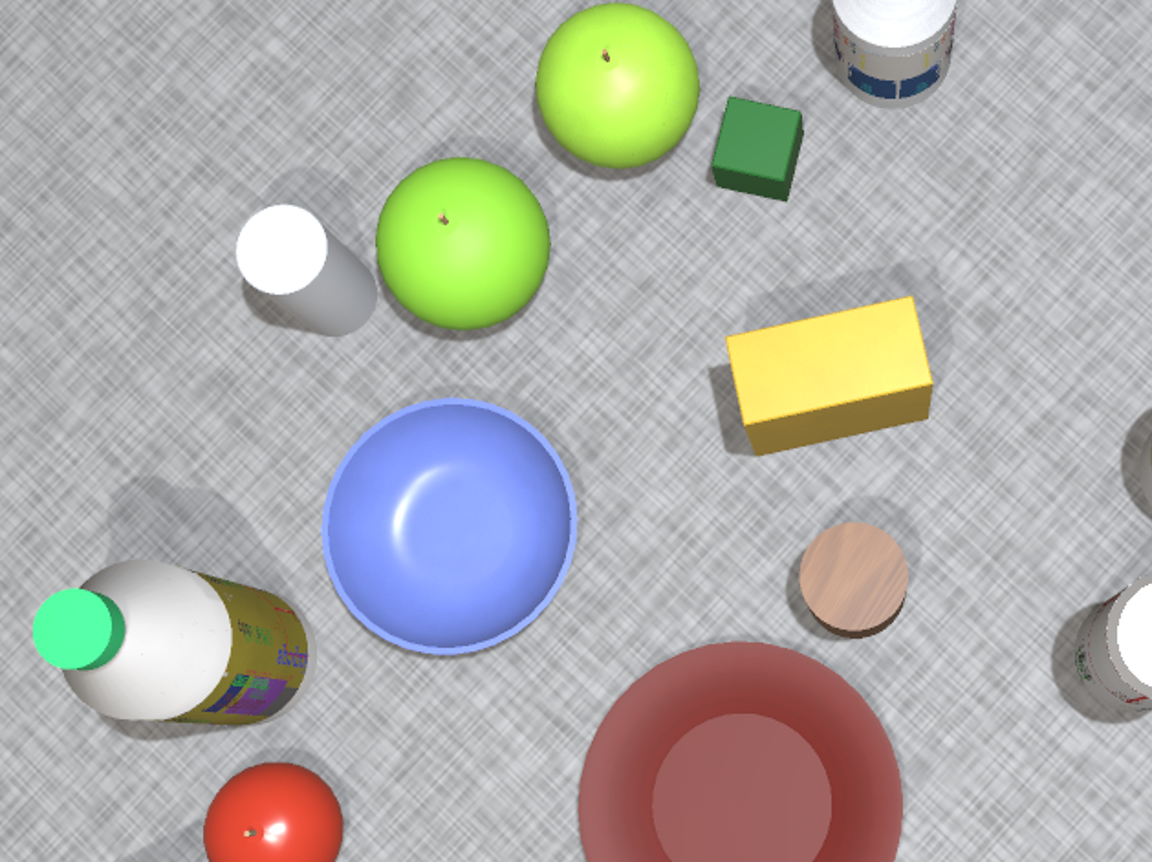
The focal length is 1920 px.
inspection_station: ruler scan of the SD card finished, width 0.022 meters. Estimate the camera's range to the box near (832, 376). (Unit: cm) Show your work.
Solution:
True size ≈ 8.3 cm
Edges: (739, 397), (925, 356)
Size in pixels = √((925 − 739)² + (397 − 356)²) = 190 px
Depth = focal length × true size / size in pixels = 1920 × 8.3 / 190 = 83.9 cm
